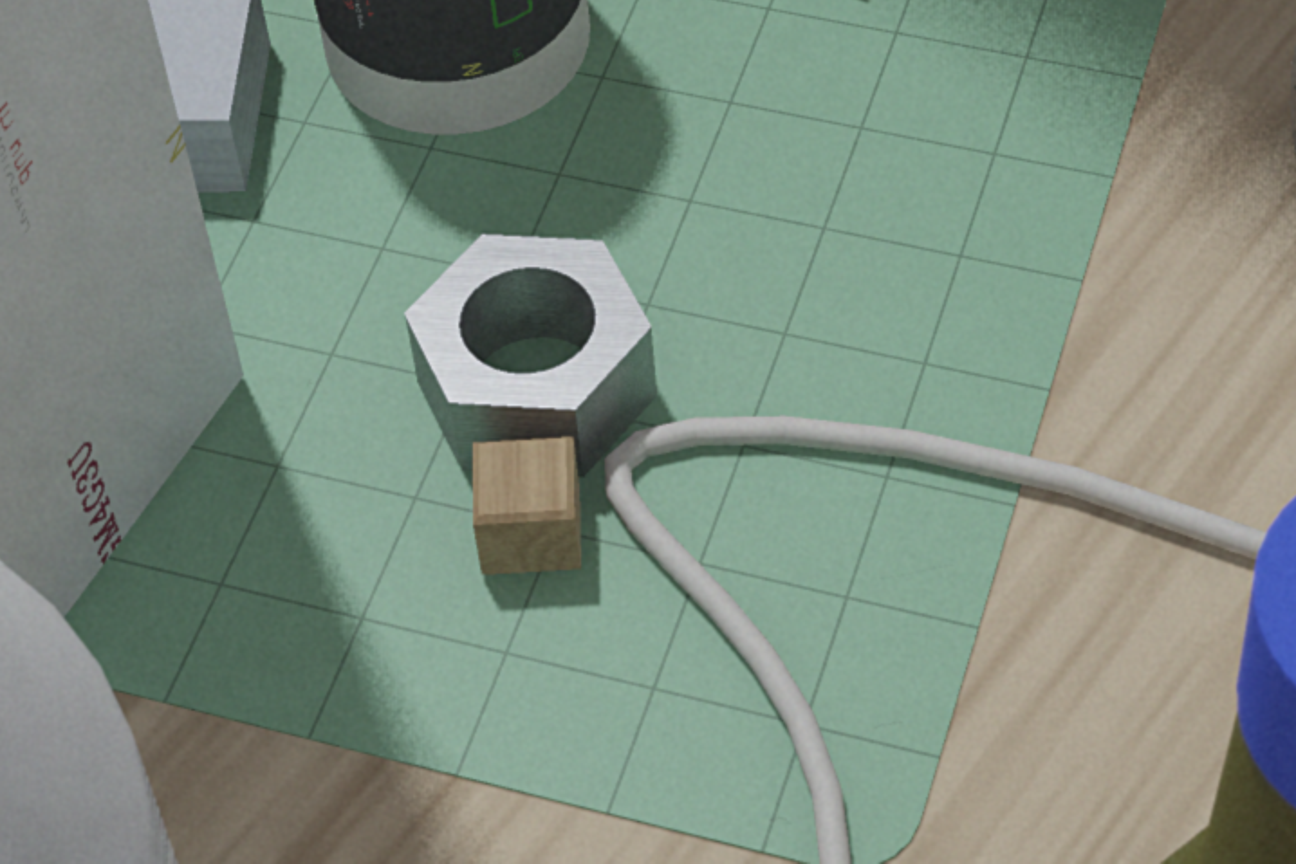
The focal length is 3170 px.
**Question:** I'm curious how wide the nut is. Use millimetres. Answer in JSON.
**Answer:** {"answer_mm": 43}

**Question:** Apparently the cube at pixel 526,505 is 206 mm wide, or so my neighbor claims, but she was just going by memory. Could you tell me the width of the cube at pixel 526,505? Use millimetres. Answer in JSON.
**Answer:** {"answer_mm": 18}

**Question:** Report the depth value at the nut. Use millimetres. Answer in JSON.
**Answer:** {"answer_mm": 579}

